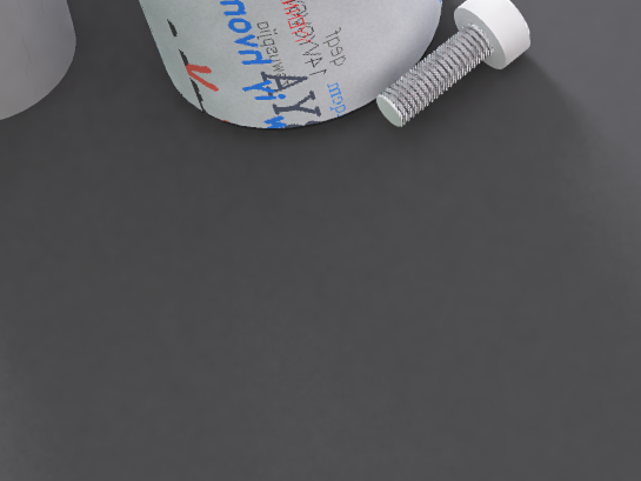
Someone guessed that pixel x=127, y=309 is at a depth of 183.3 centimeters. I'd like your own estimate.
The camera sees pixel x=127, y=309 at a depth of 70.9 centimeters.
